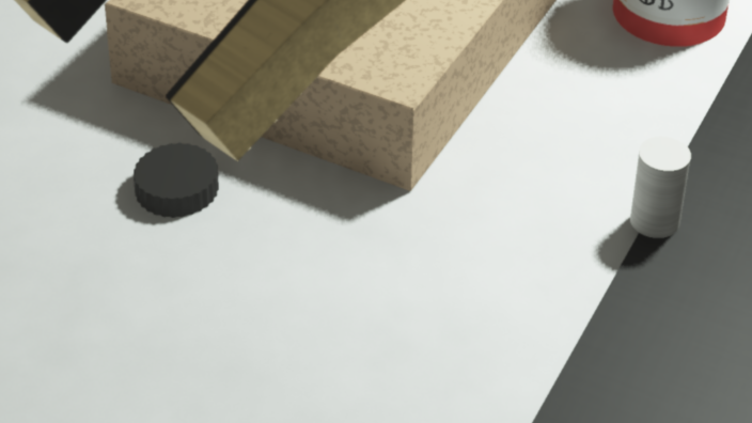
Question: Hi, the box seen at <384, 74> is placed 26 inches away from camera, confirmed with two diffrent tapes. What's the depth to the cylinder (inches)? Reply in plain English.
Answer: The range from the camera to the cylinder is 25 inches.

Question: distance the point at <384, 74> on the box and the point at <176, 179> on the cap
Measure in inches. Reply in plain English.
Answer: Measured point to point, the point at <384, 74> on the box and the point at <176, 179> on the cap are 3 inches apart.

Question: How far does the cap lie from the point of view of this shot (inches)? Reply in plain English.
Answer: Relative to the camera, the cap sits at a depth of 26 inches.

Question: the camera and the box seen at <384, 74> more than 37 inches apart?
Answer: no

